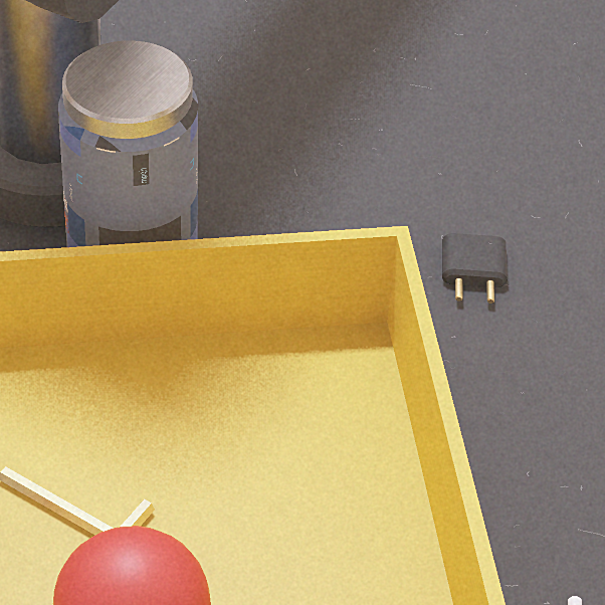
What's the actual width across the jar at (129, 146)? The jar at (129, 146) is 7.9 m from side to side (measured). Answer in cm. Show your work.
7.9 m can't be right, so I'll go by the picture.
Distance: about 105.2 cm
Edge pixels: (60, 146), (197, 137)
Apparent size = sqrt((197 - 60)^2 + (146 - 137)^2) = 137 px
Focal length: about 1840 px
Real size = distance * apparent size / focal length = 105.2 * 137 / 1840 = 7.8 cm
